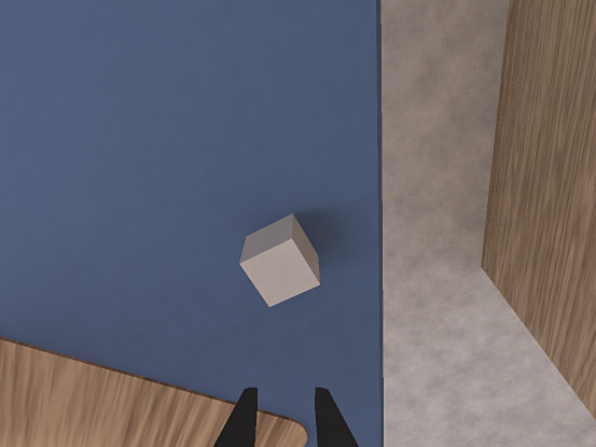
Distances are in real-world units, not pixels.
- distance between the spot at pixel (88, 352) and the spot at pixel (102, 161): 0.099m.
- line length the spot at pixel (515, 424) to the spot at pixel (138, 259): 1.198m.
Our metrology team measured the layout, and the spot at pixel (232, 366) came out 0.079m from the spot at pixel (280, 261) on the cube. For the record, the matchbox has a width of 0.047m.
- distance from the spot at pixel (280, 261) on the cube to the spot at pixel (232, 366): 0.079m.
